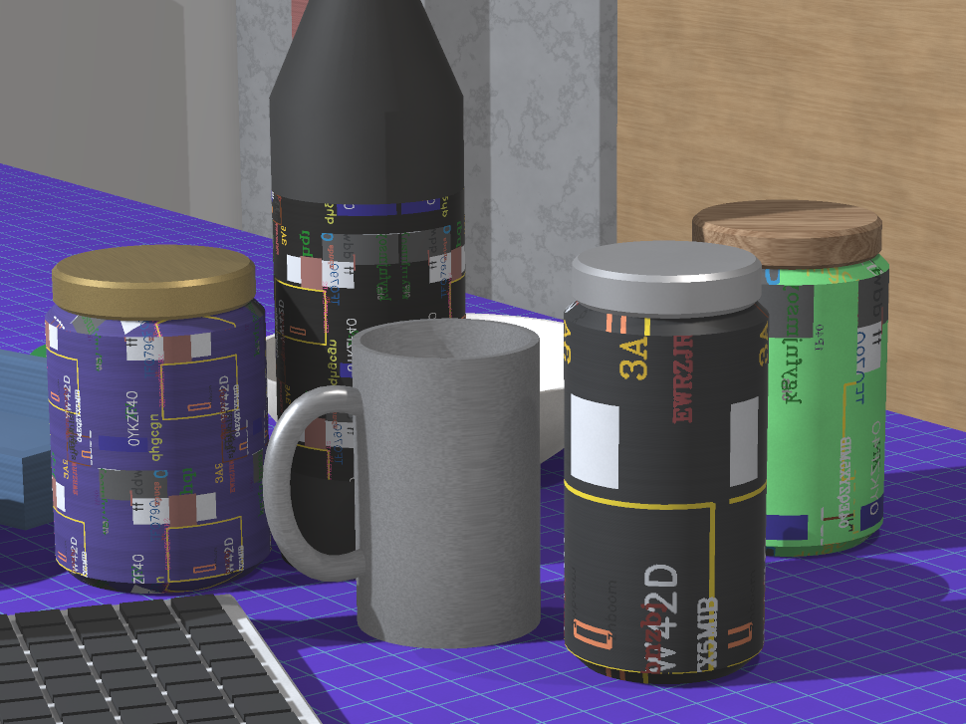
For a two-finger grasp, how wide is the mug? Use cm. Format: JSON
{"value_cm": 10.1}
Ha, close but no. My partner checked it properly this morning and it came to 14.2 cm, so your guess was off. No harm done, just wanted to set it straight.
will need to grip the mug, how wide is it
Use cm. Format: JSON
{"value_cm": 14.2}
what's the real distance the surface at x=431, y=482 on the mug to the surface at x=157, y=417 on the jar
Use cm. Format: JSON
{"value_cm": 17.3}
